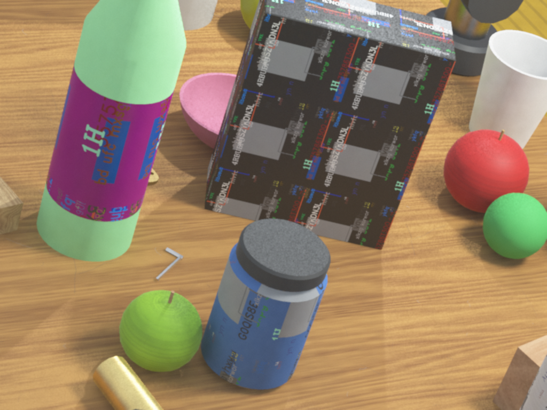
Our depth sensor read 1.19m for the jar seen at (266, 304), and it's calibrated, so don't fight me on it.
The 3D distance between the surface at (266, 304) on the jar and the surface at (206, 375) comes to 0.089m.
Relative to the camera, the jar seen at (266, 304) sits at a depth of 1.19m.
